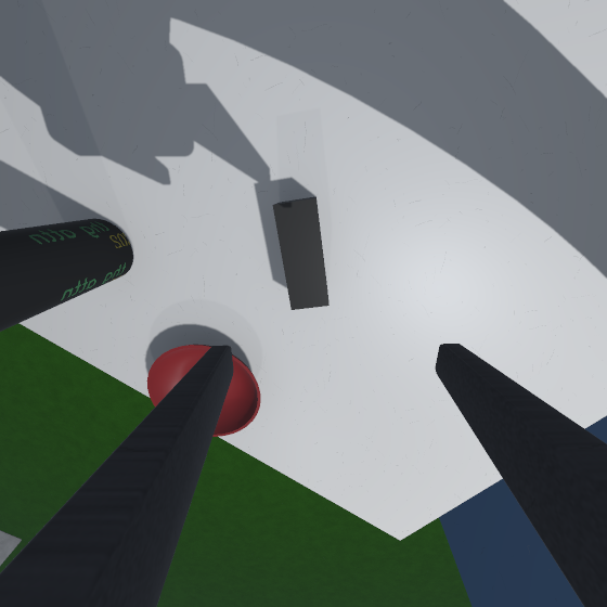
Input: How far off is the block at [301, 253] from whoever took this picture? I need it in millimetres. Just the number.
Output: 206
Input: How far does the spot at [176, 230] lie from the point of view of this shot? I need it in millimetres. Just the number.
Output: 243
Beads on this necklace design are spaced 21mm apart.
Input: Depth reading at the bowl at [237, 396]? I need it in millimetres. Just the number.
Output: 303
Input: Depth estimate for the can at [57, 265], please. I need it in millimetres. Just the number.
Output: 176
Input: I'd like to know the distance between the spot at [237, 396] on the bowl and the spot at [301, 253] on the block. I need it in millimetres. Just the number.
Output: 182
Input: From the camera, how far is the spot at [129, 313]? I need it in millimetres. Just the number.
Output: 276
